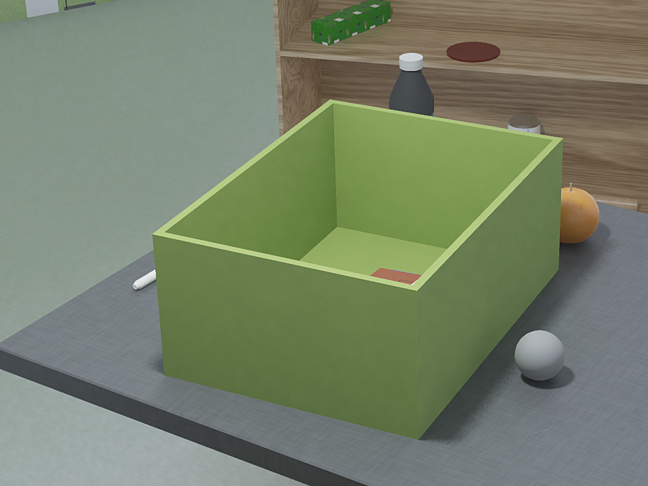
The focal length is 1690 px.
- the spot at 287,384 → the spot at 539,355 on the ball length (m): 0.3
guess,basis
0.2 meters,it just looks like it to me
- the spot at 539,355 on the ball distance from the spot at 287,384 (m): 0.3
